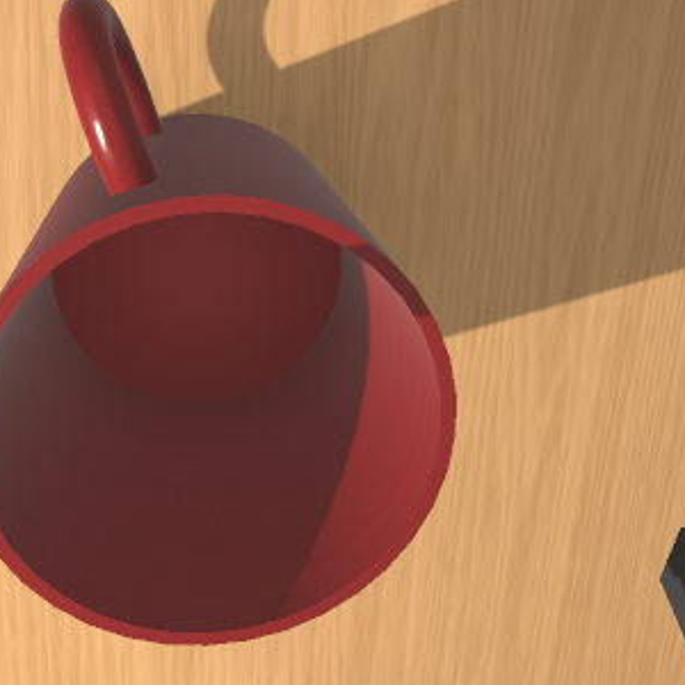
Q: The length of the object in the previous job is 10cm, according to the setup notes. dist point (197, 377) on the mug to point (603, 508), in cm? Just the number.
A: 15.4
